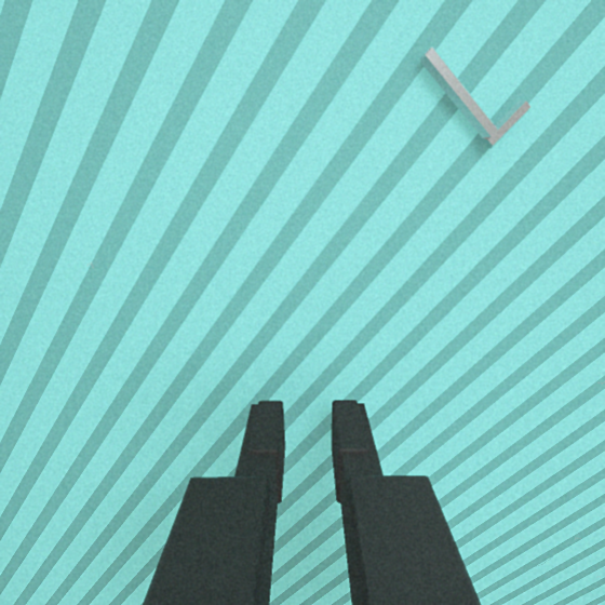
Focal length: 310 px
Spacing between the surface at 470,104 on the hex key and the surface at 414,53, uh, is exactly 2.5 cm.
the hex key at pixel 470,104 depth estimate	10.2 cm
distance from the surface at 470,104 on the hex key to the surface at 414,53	2.5 cm
